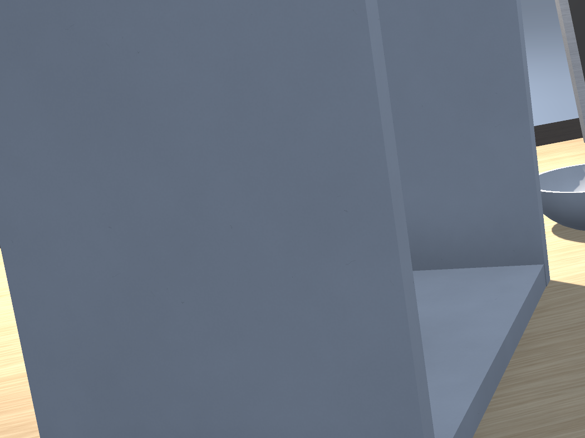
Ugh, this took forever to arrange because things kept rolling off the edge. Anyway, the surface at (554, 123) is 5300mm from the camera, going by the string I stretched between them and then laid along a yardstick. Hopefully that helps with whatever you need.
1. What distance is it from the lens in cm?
530 cm
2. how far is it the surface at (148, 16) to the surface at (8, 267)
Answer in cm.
About 11.6 cm
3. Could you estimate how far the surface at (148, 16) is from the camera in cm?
About 40 cm
